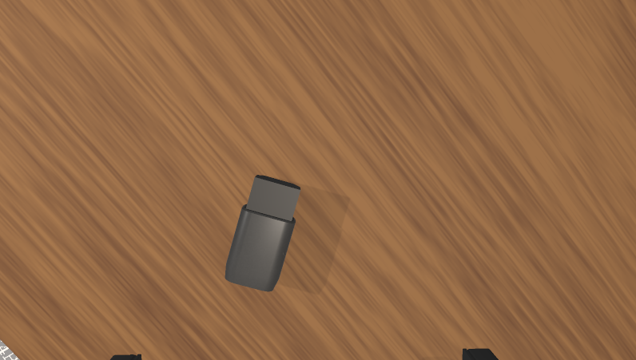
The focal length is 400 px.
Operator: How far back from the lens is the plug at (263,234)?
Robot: about 0.177 m
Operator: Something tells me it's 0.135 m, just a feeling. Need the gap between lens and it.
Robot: about 0.177 m
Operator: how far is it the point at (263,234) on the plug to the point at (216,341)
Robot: about 0.066 m
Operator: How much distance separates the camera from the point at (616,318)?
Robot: about 0.211 m
